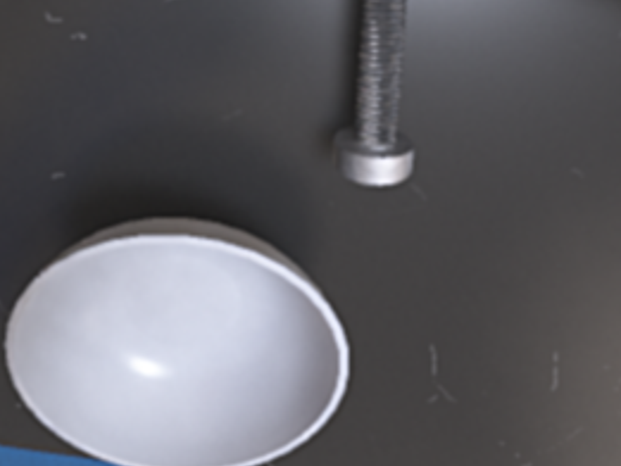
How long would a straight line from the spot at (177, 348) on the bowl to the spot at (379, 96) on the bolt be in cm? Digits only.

16.2

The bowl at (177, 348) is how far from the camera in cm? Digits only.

28.9

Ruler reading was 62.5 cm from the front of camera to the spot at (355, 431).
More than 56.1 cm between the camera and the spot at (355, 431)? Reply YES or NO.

YES

